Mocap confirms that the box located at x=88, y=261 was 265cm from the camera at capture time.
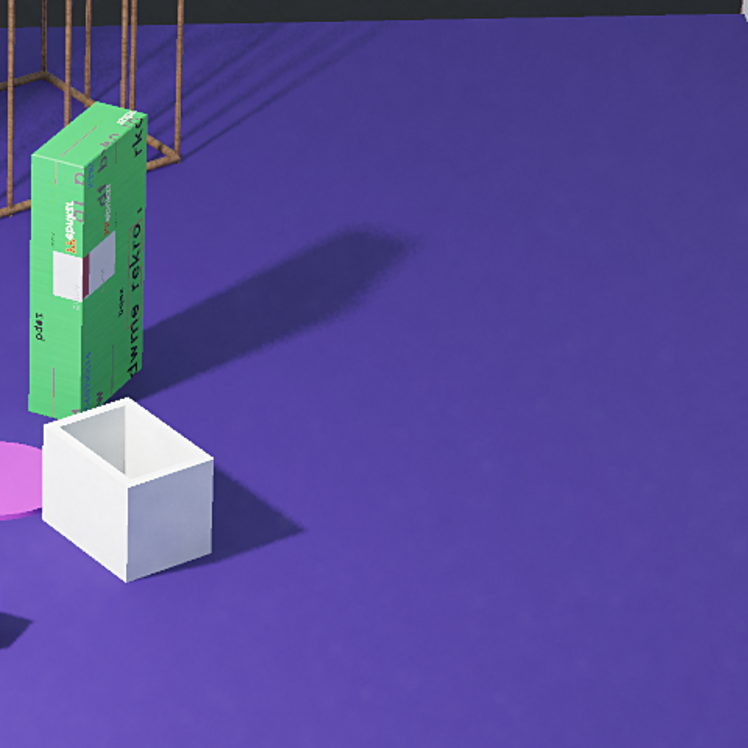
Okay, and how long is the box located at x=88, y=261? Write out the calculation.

Depth = 265.0 cm (your figure)
Opposite edges: (83, 412), (90, 108)
Apparent span = √((90 − 83)² + (412 − 108)²) = 304 px
Focal length ≈ 5410 px
Real span = depth × apparent span / focal length = 265.0 × 304 / 5410 = 14.9 cm
